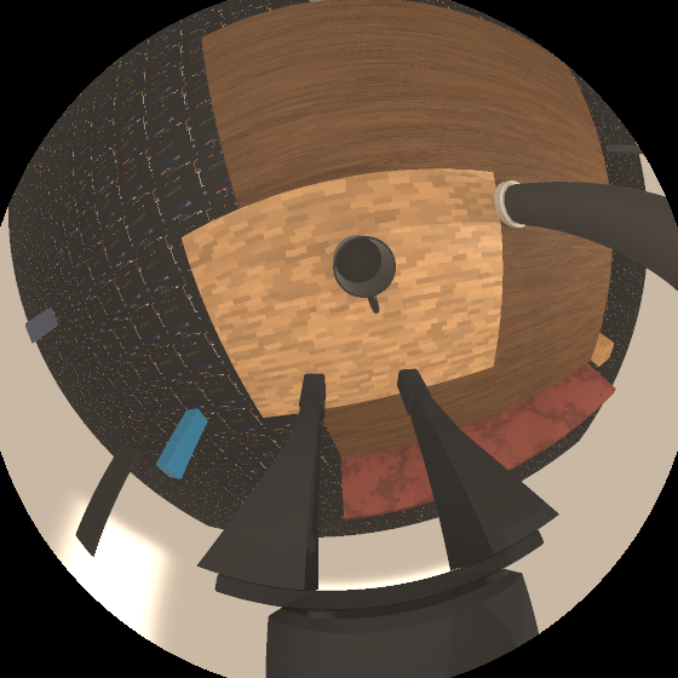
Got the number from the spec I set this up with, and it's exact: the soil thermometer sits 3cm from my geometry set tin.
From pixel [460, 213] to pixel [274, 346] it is 40cm.
